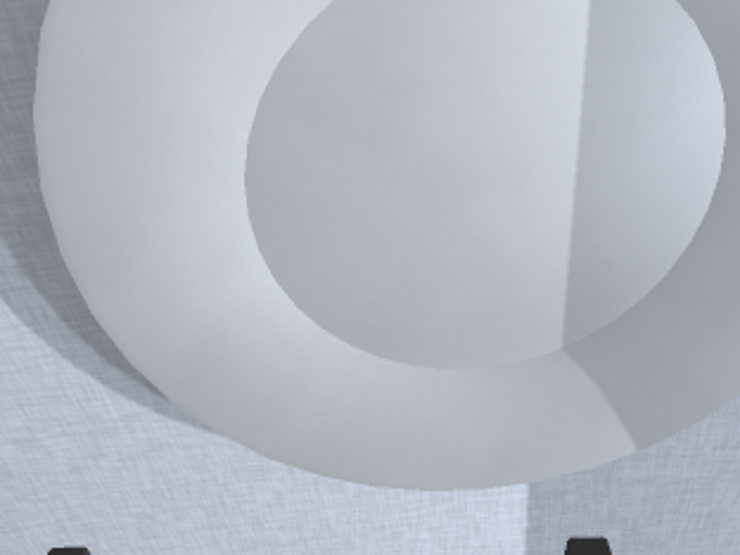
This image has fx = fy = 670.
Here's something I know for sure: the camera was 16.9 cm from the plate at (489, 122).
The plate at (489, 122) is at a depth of 16.9 cm.
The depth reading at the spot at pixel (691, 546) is 29 cm.
